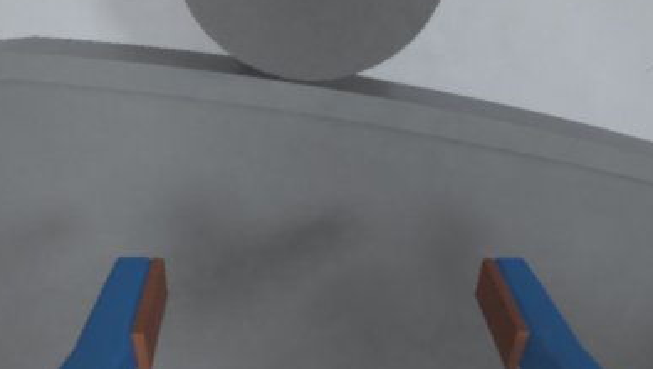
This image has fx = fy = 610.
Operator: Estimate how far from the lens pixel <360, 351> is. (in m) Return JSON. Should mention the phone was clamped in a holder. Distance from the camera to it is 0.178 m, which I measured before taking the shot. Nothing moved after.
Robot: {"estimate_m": 0.178}
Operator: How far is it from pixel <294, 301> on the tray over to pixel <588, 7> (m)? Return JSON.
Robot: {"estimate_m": 0.11}
